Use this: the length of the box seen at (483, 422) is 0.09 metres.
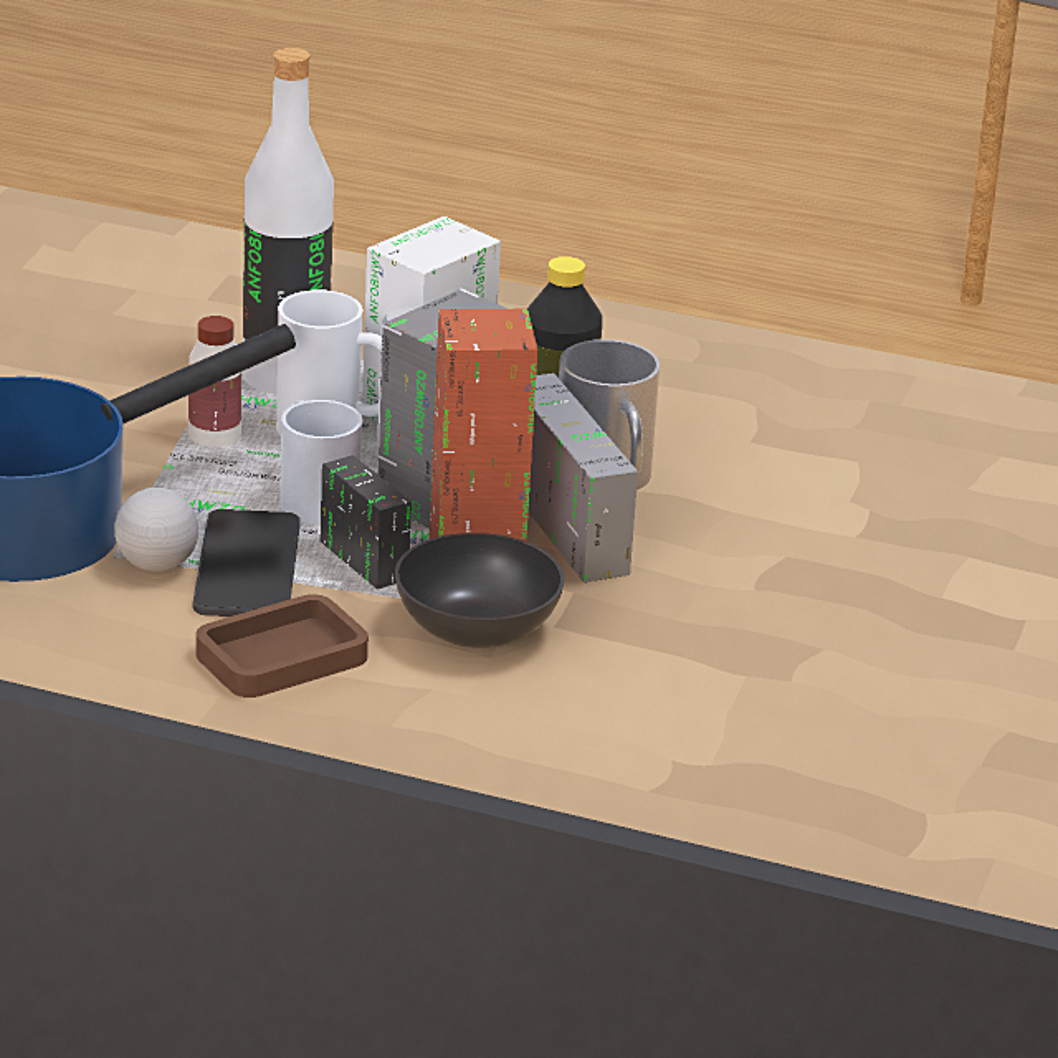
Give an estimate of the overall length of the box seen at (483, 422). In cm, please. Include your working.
Real size ≈ 9.0 cm, as given
No estimate is needed, so the answer is 9.0 cm.
